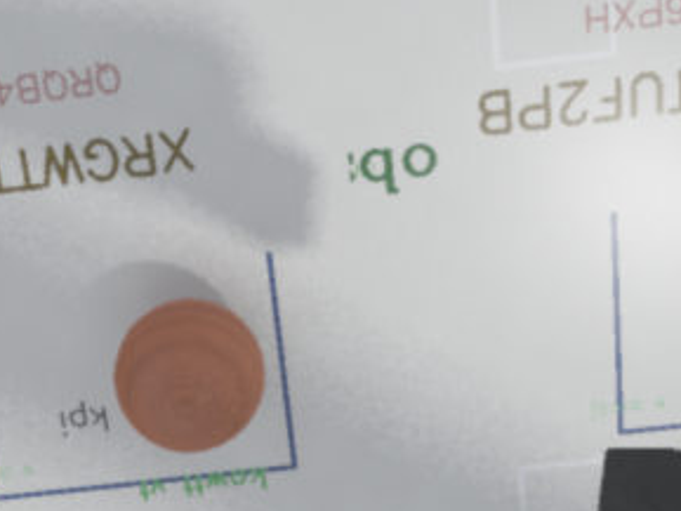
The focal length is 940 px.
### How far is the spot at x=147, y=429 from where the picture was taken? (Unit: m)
0.172 m

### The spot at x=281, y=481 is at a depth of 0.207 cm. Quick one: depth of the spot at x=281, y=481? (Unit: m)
0.207 cm can't be right. It looks like about 0.207 m.

